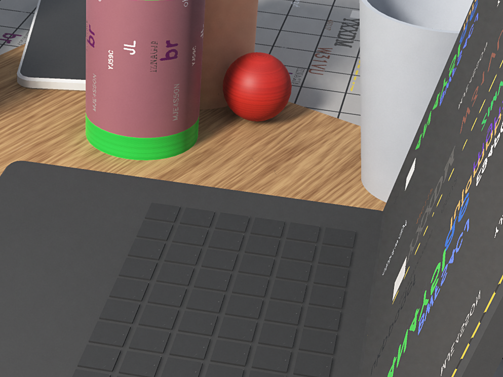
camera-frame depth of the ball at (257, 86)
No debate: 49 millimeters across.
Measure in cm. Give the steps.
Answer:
True span = 4.9 cm (from the question)
Edges: (223, 86), (291, 86)
Span in pixels = 291 − 223 = 68 px
Focal length ≈ 1340 px
Depth = focal length × true span ÷ span in pixels = 1340 × 4.9 ÷ 68 = 96.6 cm
